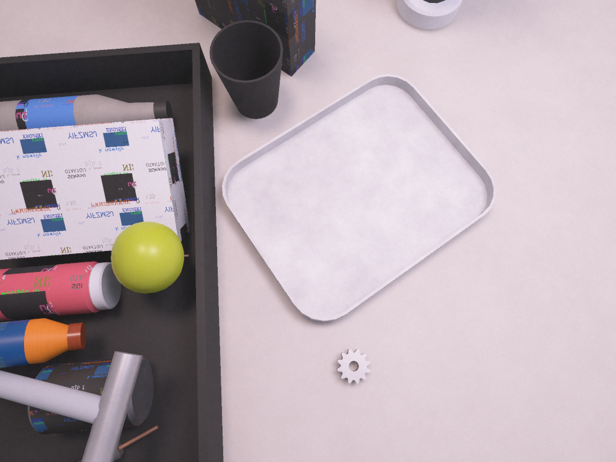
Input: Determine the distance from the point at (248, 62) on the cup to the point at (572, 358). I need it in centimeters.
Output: 58cm.
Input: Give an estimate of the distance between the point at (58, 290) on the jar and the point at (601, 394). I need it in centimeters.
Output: 66.3cm.
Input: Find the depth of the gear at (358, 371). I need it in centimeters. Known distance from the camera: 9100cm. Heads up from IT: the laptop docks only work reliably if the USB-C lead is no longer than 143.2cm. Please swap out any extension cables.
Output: It looks closer to 50.7cm, so I'd double-check that 9100cm.
